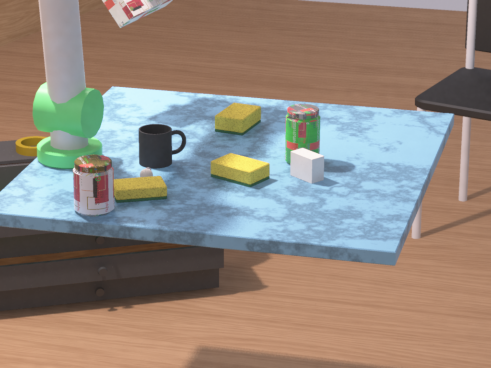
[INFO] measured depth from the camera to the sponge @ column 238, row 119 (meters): 4.02
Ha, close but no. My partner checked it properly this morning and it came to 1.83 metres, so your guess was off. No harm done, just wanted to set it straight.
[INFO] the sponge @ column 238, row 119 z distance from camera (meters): 1.83
